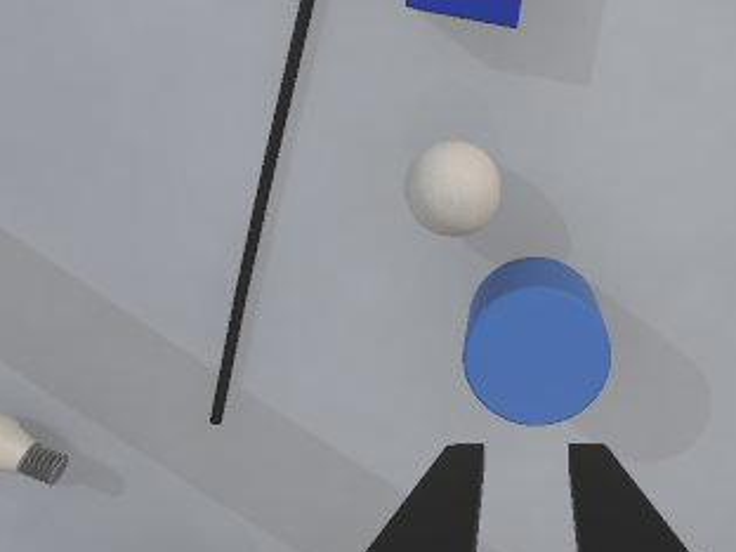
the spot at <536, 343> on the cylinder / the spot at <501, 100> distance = 82 mm.
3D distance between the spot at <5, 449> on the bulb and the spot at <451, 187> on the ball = 186 mm.
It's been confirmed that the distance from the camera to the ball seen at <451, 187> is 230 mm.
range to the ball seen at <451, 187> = 230 mm.
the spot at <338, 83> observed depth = 256 mm.
